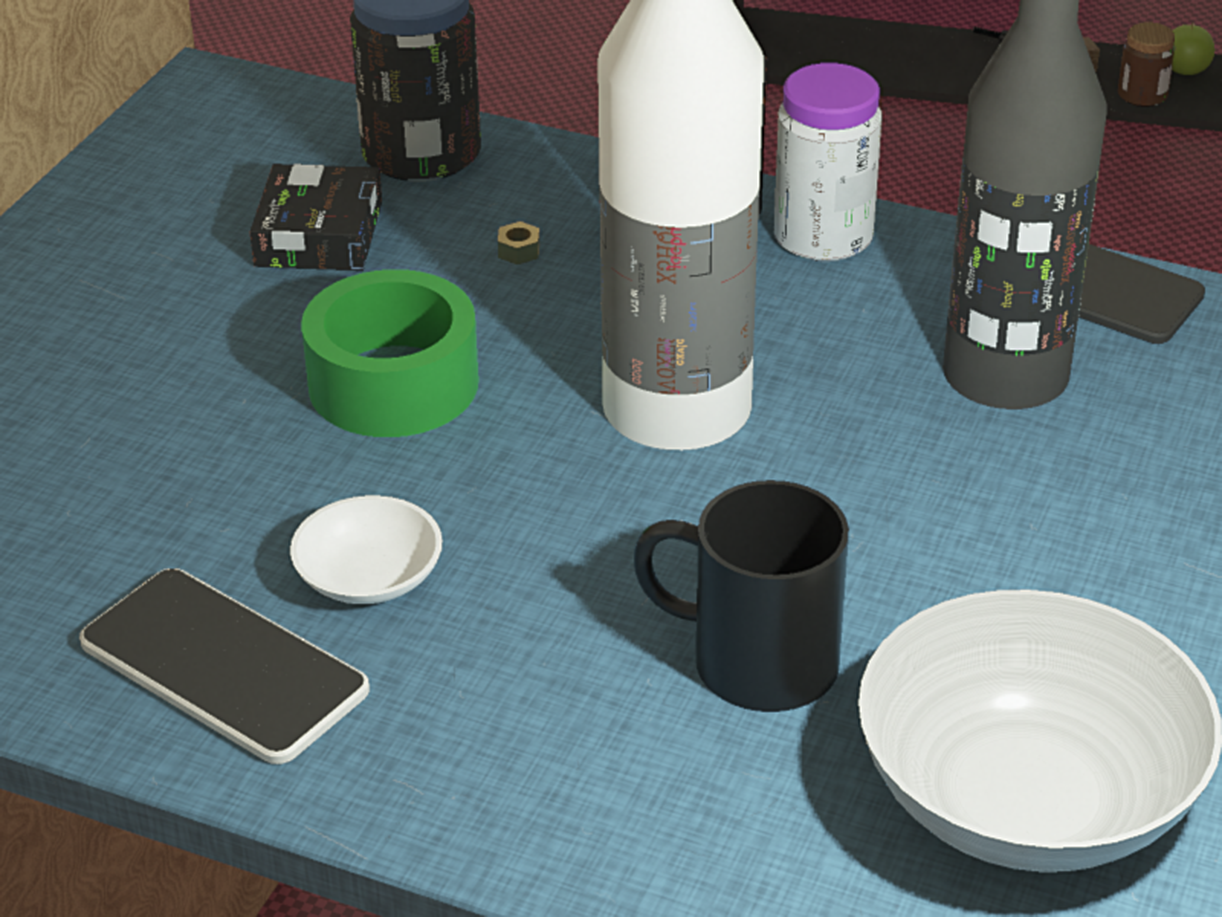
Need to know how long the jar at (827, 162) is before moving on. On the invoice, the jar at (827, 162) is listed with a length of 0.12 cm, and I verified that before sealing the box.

About 0.12 m, going by the photo. Is 0.12 cm a typo?

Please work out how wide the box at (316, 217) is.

approx. 0.08 m

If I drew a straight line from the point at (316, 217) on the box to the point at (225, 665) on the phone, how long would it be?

approx. 0.39 m

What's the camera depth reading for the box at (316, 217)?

approx. 1.56 m

